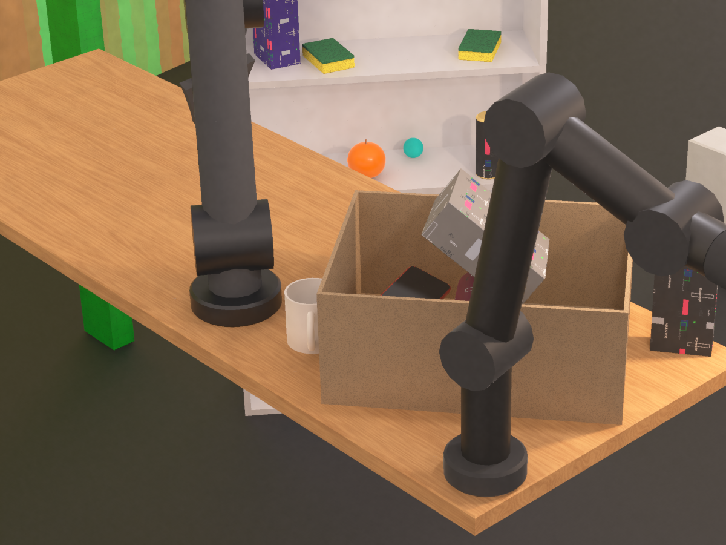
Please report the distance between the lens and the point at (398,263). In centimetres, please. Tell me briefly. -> It's 263 cm away.
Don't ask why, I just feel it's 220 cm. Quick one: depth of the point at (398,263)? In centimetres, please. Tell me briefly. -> I'd say 263 cm.
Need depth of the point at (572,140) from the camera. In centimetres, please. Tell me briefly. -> Maybe 196 cm.
